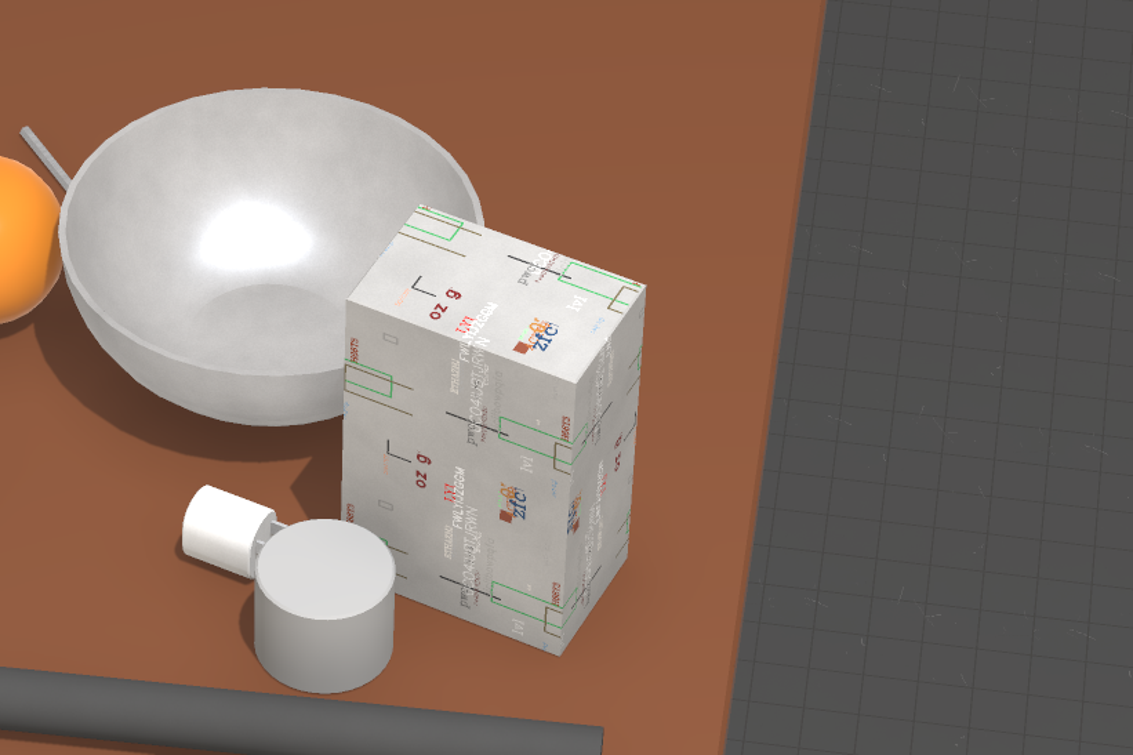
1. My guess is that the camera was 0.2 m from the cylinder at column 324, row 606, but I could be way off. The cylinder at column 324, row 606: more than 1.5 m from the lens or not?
yes
